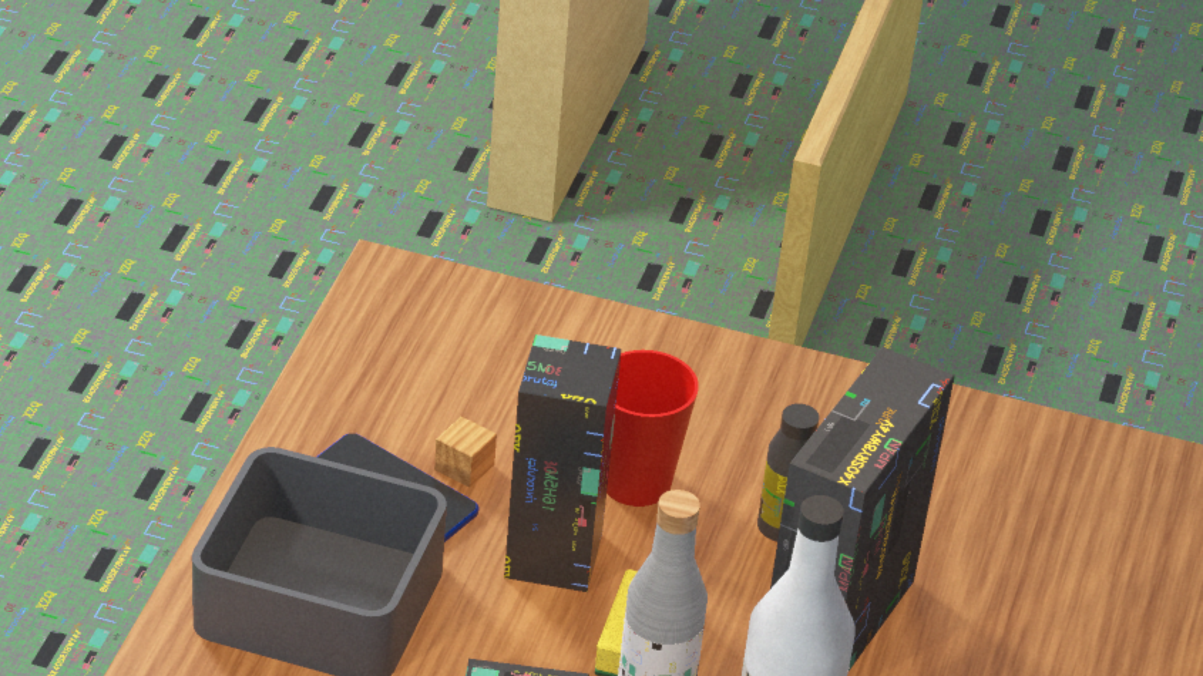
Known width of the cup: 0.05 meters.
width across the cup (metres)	0.05
